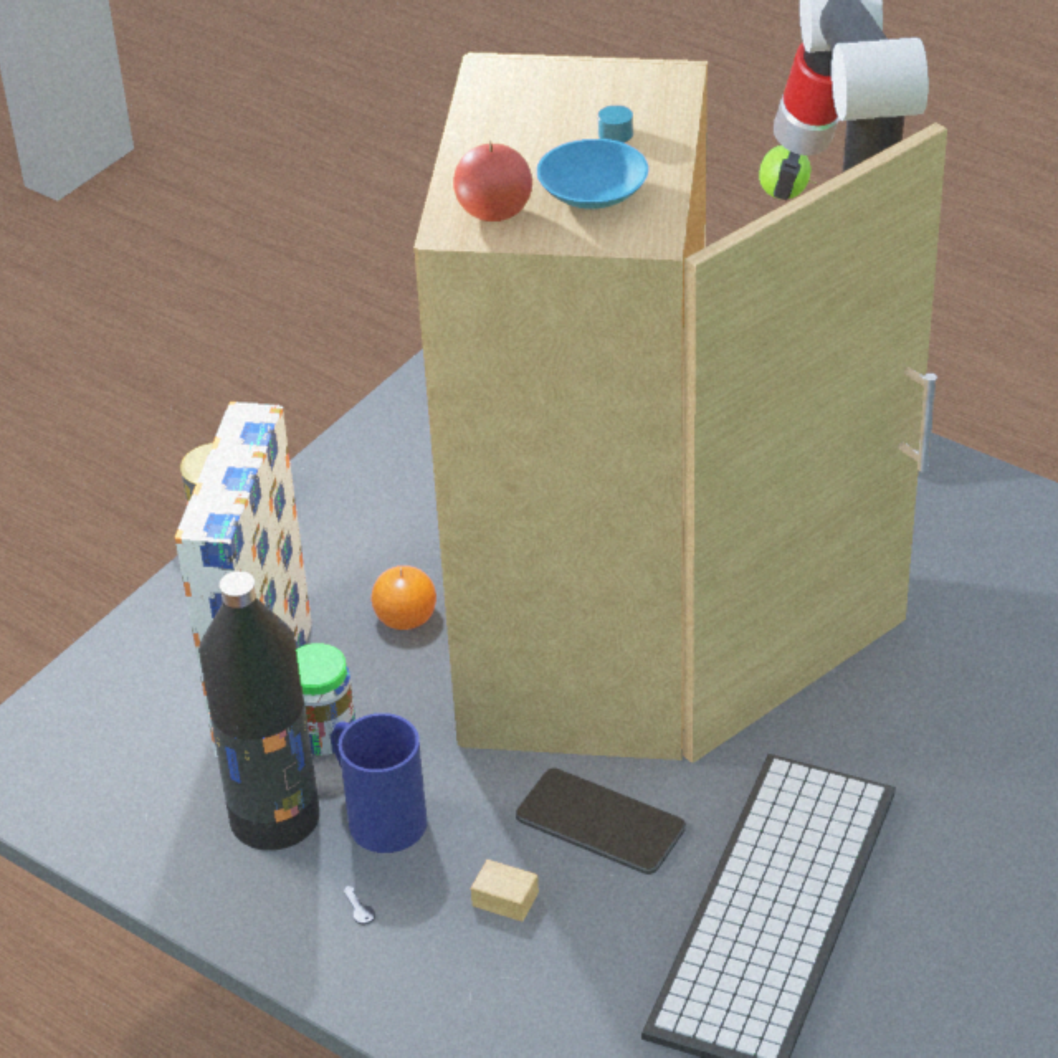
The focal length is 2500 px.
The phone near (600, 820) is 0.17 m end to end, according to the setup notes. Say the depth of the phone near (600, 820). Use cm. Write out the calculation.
Actual size = 17.0 cm, as given
Endpoints: (530, 792), (671, 849)
Size in pixels = √((671 - 530)² + (849 - 792)²) = 152 px
Depth = focal length × actual size / size in pixels = 2500 × 17.0 / 152 = 279.6 cm
